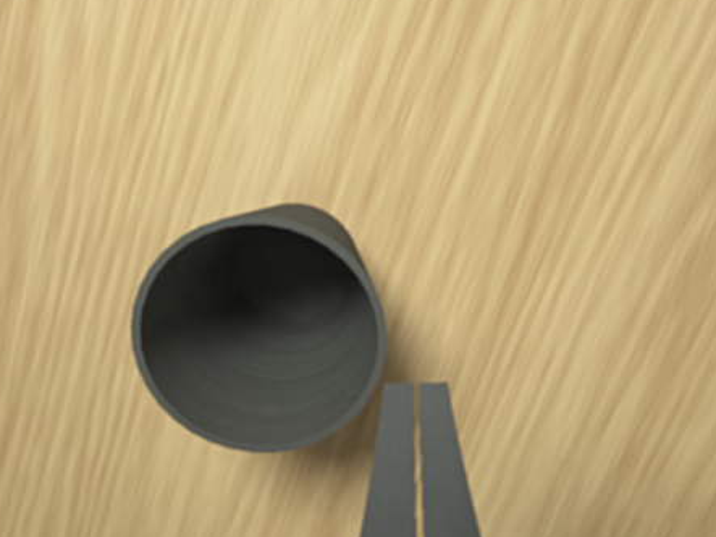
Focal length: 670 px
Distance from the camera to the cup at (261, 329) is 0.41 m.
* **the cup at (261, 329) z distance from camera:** 0.41 m
